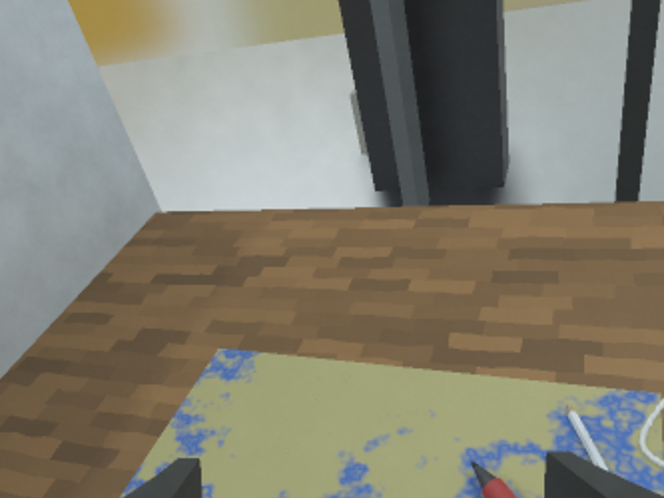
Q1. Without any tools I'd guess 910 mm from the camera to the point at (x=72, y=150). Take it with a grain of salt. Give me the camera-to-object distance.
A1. About 762 mm from the camera.

